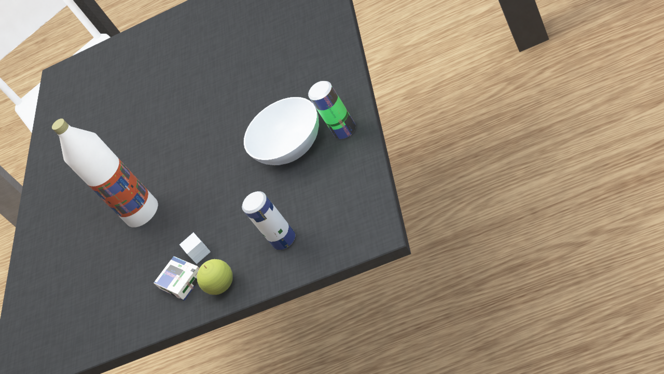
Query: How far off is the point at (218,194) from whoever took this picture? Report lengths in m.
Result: 2.04
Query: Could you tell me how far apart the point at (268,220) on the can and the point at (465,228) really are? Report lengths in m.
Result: 1.08
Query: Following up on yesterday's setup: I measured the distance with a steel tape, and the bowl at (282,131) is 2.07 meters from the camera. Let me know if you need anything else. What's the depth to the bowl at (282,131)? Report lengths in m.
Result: 2.07
